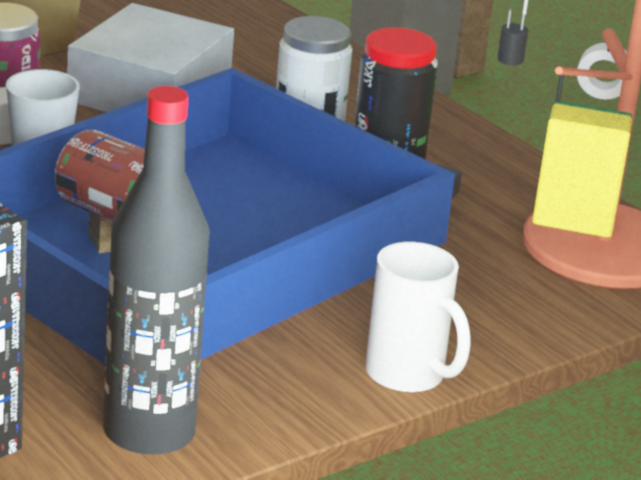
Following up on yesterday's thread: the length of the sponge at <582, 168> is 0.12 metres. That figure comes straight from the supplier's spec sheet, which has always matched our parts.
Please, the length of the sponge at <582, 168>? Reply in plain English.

0.12 metres, going by the figure you gave.

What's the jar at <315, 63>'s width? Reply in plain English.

0.08 metres wide.

